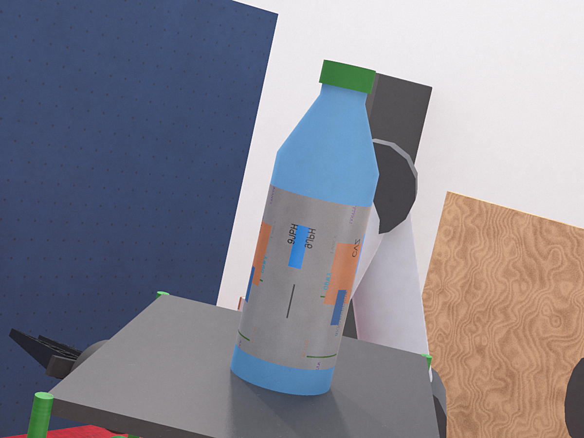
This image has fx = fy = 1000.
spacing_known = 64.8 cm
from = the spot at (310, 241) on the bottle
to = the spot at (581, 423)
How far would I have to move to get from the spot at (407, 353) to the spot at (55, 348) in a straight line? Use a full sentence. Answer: The segment joining the spot at (407, 353) and the spot at (55, 348) has a length of 40 cm.
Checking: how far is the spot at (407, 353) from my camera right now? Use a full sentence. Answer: In camera coordinates, the spot at (407, 353) has a depth of 70 cm.
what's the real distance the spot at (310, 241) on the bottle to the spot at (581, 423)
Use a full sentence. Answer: As the crow flies, the spot at (310, 241) on the bottle to the spot at (581, 423) is 64.8 cm.
